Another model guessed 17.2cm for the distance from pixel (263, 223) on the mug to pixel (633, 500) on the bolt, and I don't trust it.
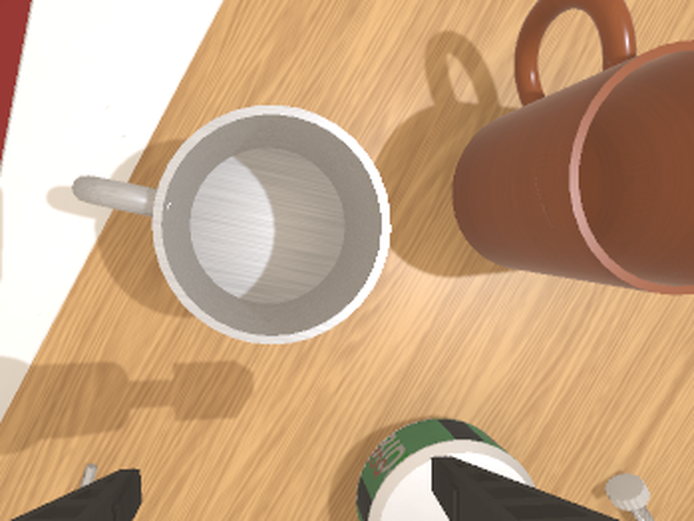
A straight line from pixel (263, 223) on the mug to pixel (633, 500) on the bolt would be 23.7cm long.
